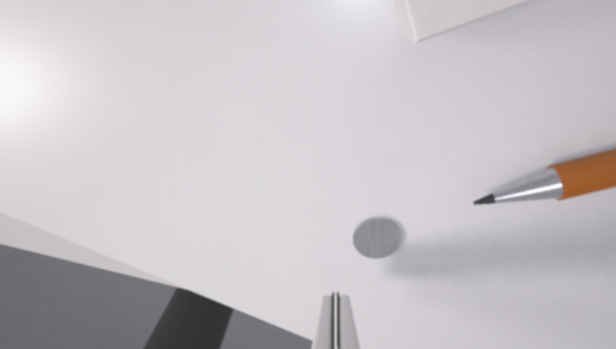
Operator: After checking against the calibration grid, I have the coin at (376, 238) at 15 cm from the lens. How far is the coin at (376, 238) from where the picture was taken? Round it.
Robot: Depth: 15 cm.
